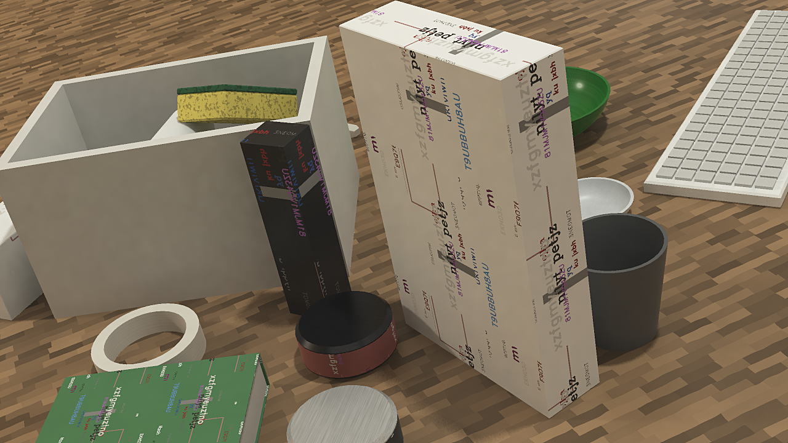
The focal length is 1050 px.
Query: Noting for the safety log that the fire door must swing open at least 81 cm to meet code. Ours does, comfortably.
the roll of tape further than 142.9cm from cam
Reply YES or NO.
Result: NO
